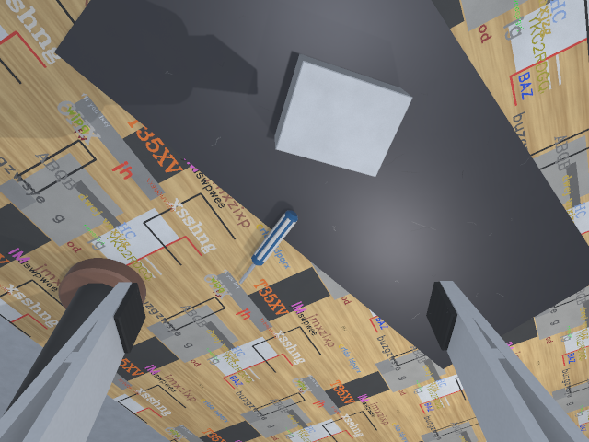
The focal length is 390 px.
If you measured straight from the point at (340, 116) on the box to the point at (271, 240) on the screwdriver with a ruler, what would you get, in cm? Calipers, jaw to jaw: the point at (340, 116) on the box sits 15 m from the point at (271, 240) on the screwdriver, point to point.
About 15.3 centimeters, going by the photo. Is 15 m a typo?

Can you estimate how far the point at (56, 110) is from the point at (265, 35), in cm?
Approx. 19.7 centimeters.

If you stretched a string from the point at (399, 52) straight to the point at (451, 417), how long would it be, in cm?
Approx. 60 centimeters.

